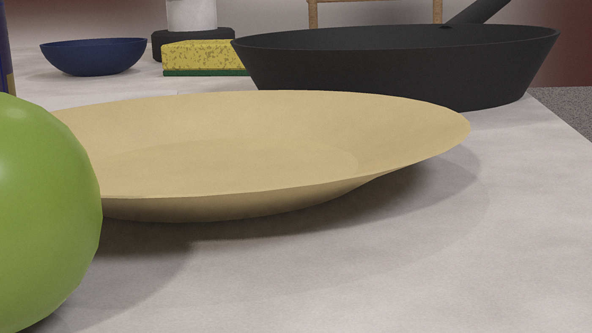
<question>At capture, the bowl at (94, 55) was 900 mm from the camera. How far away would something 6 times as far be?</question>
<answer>Going by the figure you gave, it's 5400 mm.</answer>
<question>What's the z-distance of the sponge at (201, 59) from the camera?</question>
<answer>Depth: 888 mm.</answer>
